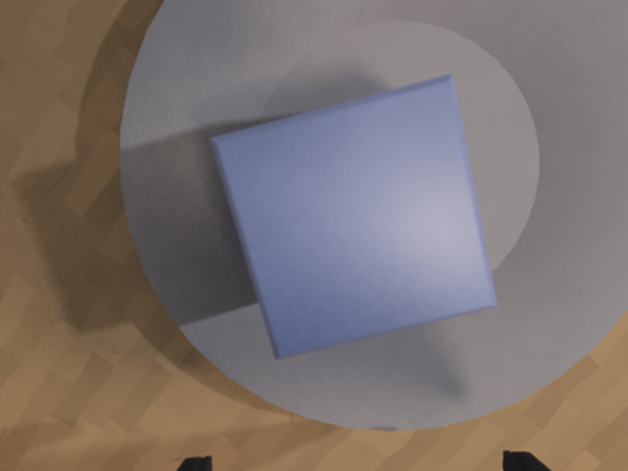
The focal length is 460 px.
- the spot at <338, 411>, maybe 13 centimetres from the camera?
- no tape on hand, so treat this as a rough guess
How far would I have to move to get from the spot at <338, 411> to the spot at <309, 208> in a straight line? 7.8 centimetres
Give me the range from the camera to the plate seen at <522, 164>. 13.5 centimetres
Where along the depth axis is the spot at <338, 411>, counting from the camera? 13.9 centimetres
